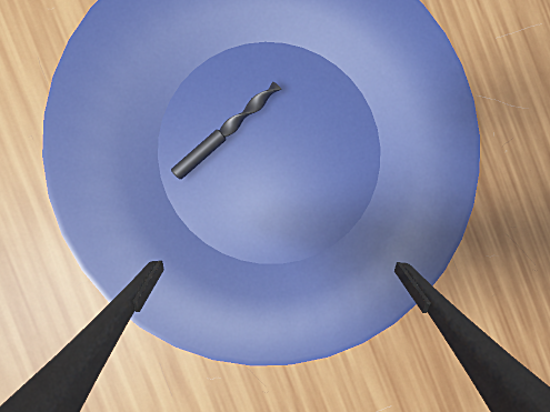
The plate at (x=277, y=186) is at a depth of 0.16 m.
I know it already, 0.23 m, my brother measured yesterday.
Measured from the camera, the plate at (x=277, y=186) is 0.23 m away.
